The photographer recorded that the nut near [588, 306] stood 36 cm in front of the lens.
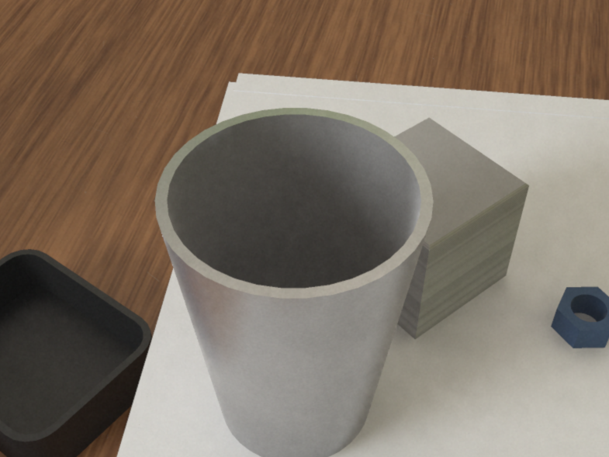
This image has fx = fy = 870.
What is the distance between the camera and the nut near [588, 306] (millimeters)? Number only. 360
